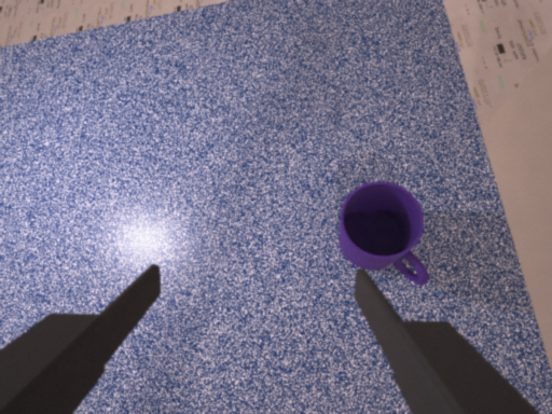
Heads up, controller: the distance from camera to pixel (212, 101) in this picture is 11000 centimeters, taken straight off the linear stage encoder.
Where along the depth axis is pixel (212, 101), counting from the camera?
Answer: About 53.3 centimeters, going by the photo. Is 11000 centimeters a typo?
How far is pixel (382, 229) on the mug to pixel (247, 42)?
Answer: 38.5 centimeters
